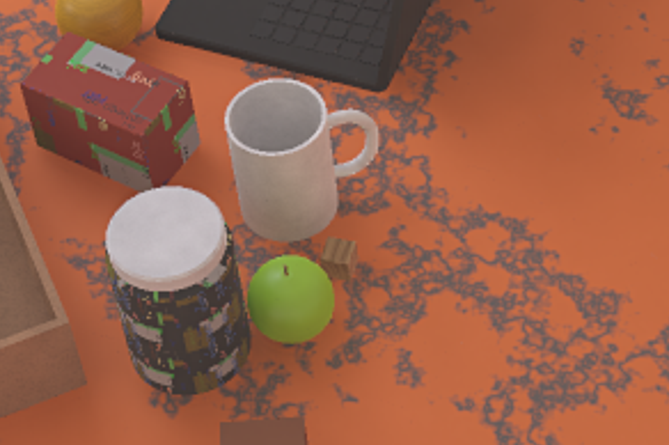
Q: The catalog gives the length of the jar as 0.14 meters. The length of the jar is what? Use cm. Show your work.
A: Physical size = 14.0 cm (from the question)
Answer: 14.0 cm
